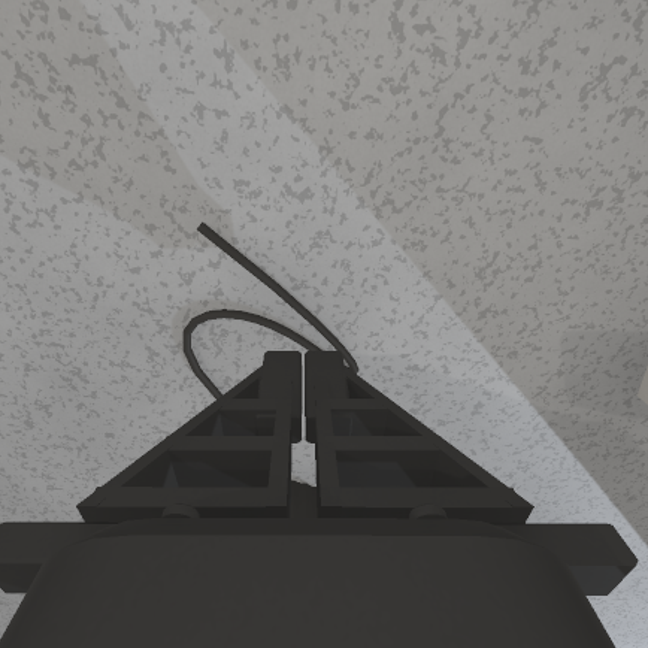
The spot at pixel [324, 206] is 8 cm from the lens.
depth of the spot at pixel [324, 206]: 8 cm
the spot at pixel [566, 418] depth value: 13 cm
